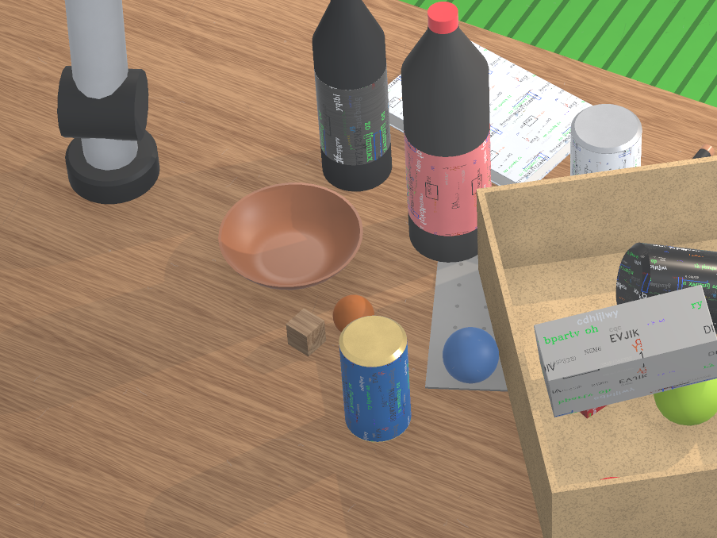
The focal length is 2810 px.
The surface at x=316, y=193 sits 2.98 m from the camera.
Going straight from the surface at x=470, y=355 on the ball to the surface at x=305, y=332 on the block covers 0.18 m.
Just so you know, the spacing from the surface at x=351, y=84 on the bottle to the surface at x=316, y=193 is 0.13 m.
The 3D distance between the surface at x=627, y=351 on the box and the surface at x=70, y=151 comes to 0.68 m.
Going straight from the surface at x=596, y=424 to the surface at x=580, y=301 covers 0.16 m.
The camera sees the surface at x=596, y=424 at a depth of 2.62 m.
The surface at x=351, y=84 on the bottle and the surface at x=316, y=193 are 0.13 m apart.
